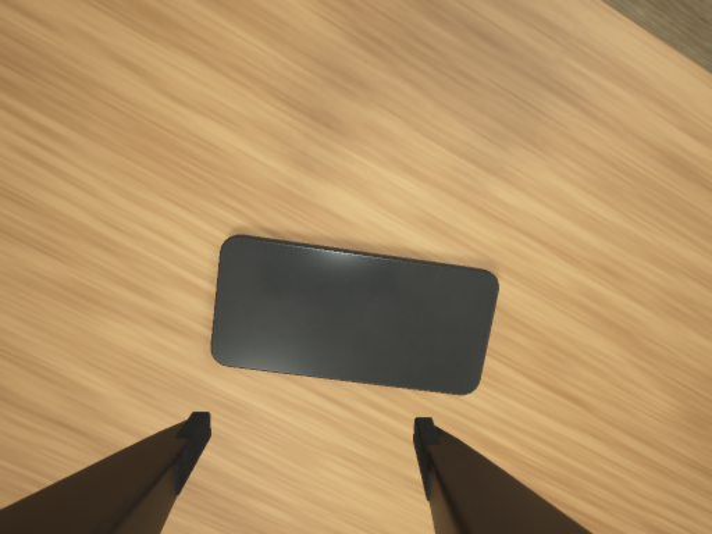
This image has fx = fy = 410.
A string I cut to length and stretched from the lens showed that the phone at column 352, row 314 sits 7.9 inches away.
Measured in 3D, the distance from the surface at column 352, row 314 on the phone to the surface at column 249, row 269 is 2.1 inches.
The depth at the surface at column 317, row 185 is 7.8 inches.
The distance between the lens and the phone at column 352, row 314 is 7.9 inches.
